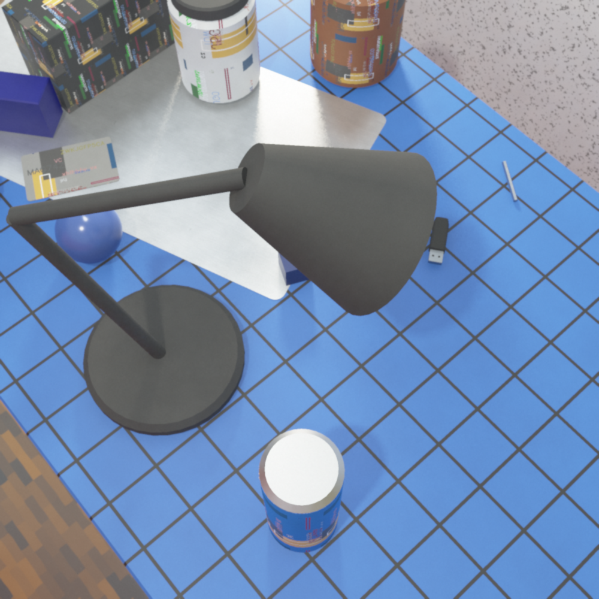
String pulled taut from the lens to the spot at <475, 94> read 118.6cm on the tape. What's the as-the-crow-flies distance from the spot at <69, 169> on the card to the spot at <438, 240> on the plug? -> It comes to 35cm.
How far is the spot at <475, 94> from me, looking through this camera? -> The stated value is 118.6cm.
